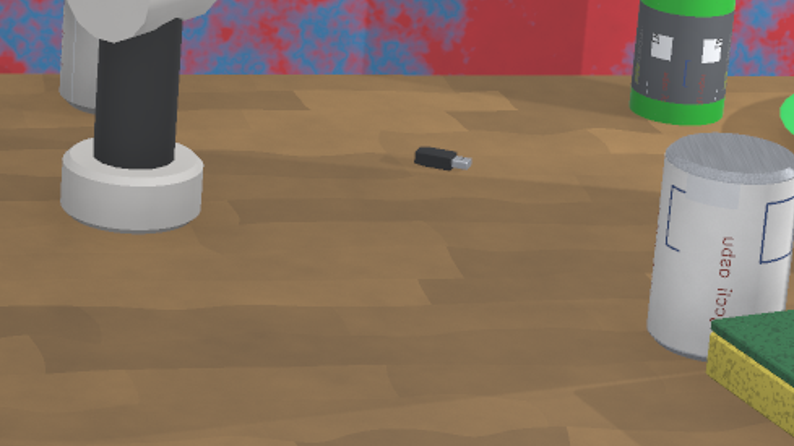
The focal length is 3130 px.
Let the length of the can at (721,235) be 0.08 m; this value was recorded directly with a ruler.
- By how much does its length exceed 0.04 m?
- 0.04 m
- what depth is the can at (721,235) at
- about 1.33 m
